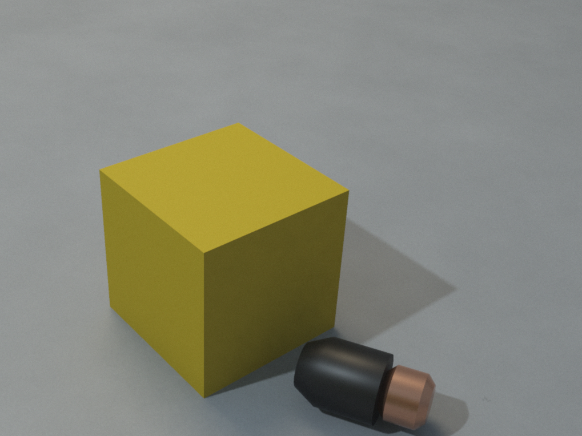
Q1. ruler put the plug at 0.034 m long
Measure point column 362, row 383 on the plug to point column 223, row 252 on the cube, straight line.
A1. 0.047 m.

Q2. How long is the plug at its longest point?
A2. 0.034 m.

